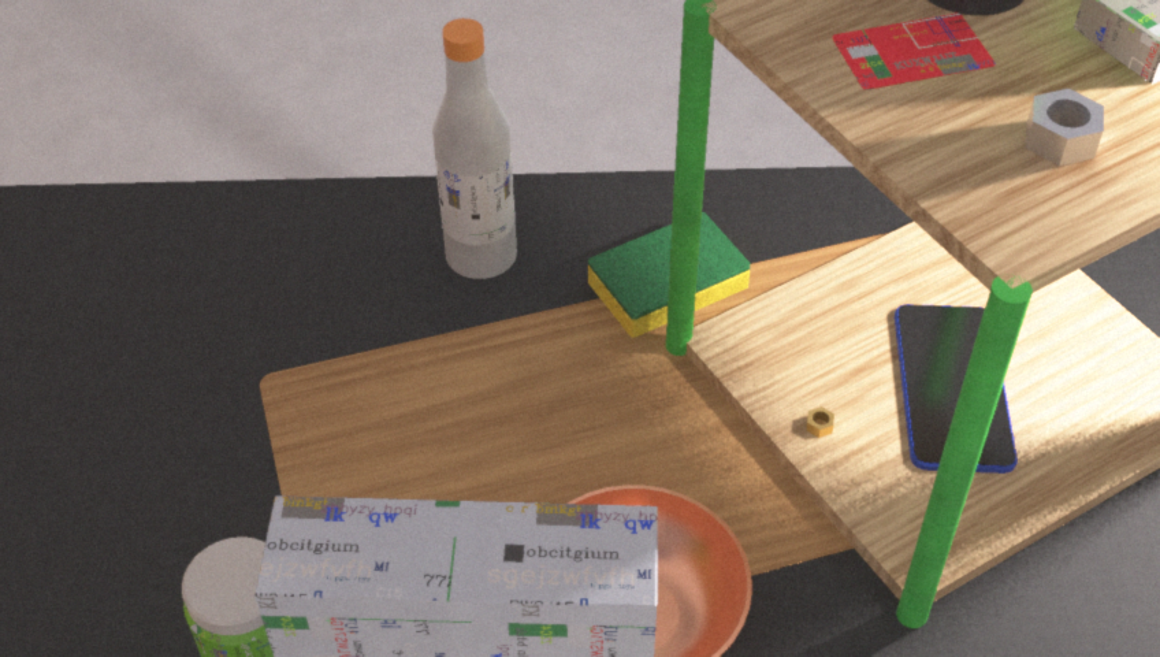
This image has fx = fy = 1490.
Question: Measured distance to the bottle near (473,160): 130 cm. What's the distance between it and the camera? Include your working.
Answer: Depth = 130.0 cm (given)
So the depth is 130.0 cm.
